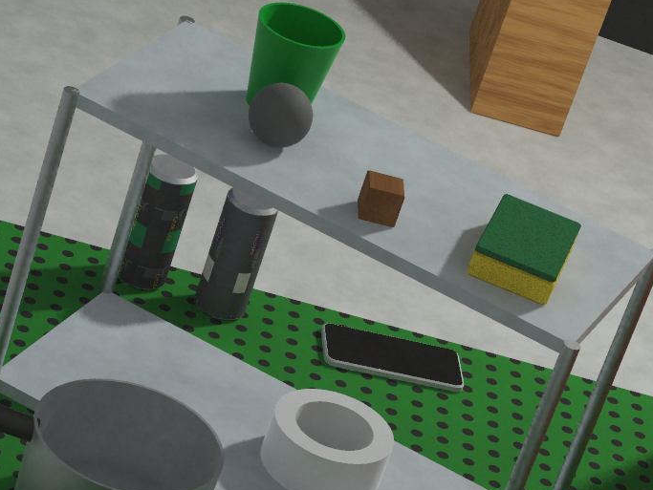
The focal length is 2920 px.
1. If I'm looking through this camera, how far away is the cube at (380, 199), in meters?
about 2.5 metres
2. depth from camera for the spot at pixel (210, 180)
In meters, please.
about 4.75 metres
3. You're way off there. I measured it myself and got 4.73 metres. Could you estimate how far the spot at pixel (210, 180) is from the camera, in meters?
4.73 metres
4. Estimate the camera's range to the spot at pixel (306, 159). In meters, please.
about 2.56 metres
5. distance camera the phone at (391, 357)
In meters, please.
about 2.93 metres
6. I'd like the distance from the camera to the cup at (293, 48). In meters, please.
about 2.56 metres
